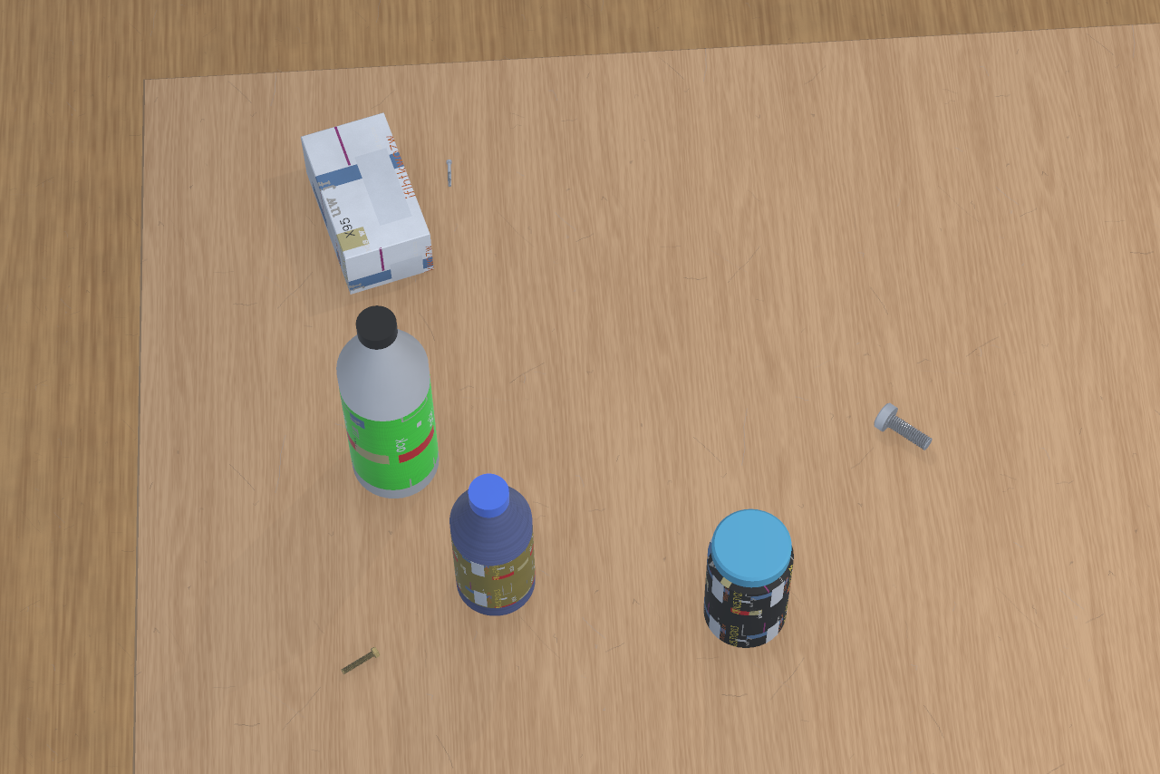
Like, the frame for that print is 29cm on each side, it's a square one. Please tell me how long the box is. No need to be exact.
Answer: 14cm
